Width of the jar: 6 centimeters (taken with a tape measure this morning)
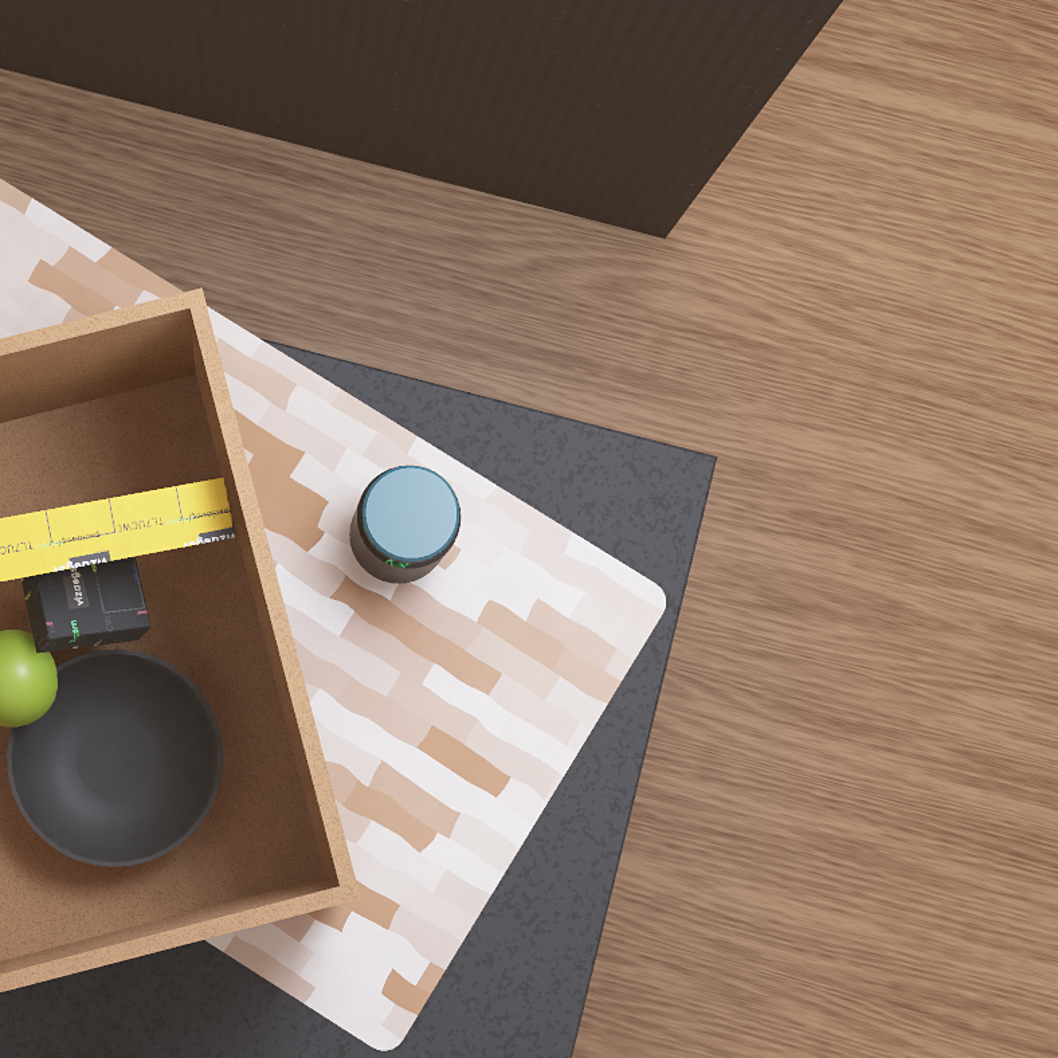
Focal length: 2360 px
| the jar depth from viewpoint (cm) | 137 |
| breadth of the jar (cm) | 6 |
